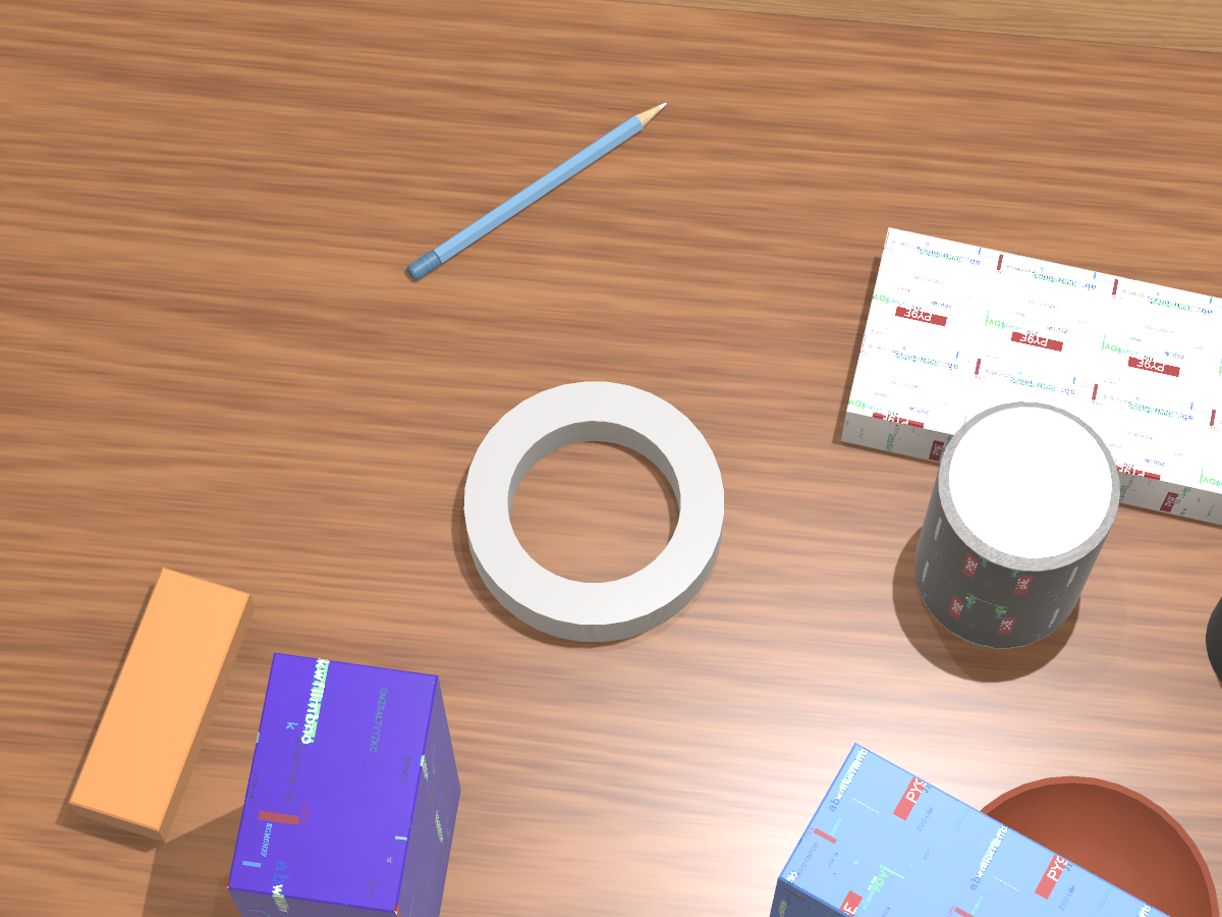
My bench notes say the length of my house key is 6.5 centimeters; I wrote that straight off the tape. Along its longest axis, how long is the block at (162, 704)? 11.3 centimeters
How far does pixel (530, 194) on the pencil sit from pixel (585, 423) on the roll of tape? 12.4 centimeters
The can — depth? 115.6 centimeters
